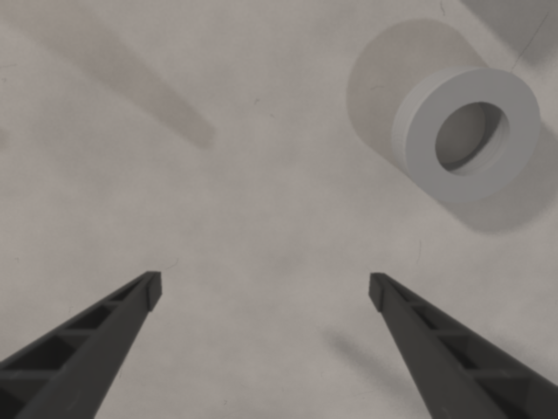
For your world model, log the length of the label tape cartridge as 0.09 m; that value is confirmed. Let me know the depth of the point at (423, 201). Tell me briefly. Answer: 0.193 m, roughly.
